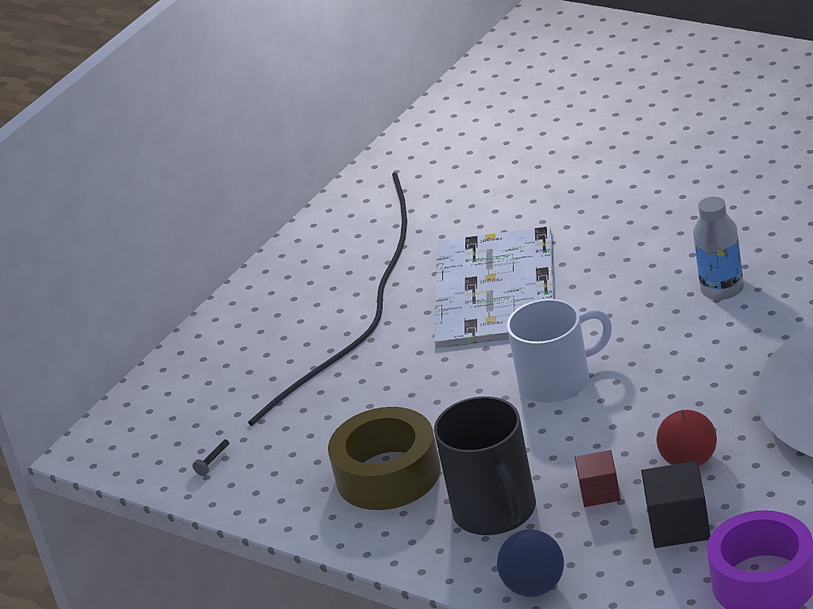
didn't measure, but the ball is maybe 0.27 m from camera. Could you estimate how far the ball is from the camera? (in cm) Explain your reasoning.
Physical size ~ 6.5 cm
Edges: (506, 539), (554, 586)
Size in the image = sqrt((554 - 506)**2 + (586 - 539)**2) = 67 px
Focal length ~ 2430 px
Distance = focal length * physical size / size in the image = 2430 * 6.5 / 67 = 235.7 cm
